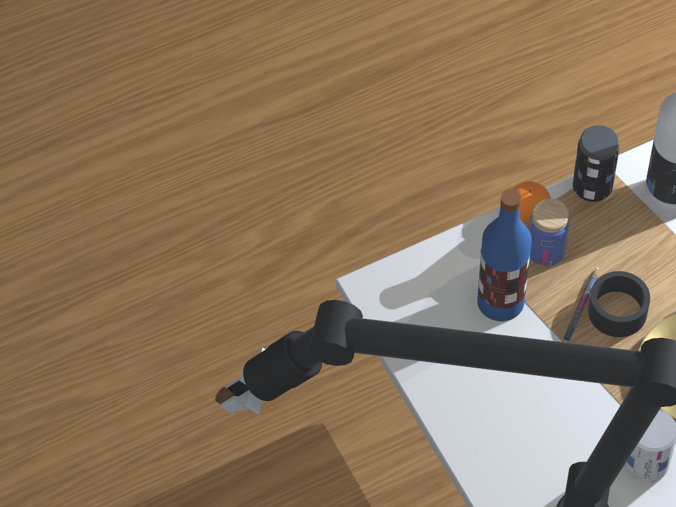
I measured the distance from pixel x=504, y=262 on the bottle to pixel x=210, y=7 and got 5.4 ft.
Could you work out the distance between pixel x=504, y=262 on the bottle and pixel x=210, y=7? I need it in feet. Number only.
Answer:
5.4
